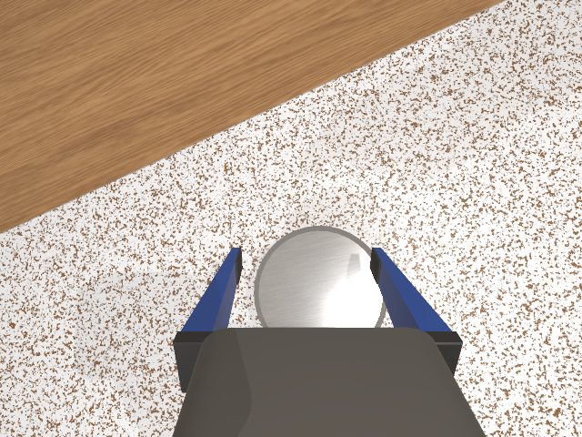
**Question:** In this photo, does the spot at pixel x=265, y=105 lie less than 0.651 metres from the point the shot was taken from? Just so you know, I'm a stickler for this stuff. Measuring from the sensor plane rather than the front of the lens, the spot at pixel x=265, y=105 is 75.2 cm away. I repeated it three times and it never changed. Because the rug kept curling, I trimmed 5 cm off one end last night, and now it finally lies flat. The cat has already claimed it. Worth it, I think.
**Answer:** No

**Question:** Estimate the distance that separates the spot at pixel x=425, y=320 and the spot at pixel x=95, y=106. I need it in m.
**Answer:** 0.912 metres

